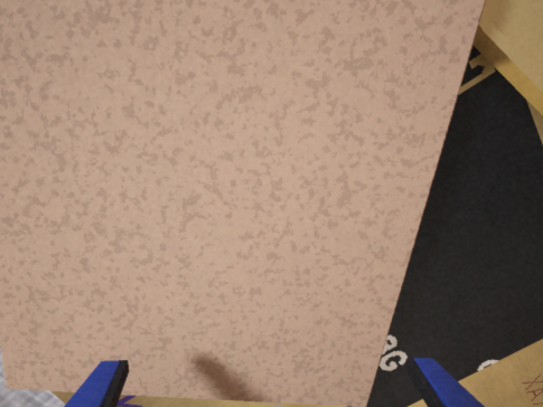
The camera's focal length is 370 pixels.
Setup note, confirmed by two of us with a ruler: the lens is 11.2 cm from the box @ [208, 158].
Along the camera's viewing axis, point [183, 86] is 10.5 cm out.
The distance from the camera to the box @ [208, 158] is 11.2 cm.
